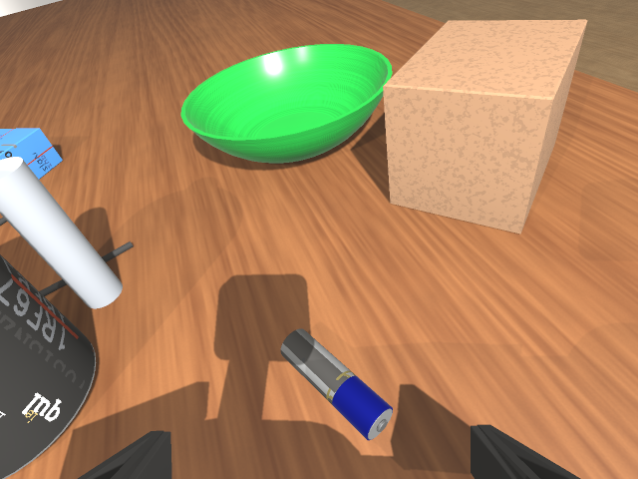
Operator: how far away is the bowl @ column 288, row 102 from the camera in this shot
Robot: I'd say 347 mm.
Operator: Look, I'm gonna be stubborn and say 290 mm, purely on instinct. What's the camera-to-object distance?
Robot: That's 347 mm.
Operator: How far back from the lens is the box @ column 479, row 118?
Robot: Looks like 174 mm.
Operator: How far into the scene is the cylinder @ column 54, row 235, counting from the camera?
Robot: Estimated at 184 mm.
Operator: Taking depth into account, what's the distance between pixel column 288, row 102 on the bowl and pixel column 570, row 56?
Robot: roughly 224 mm
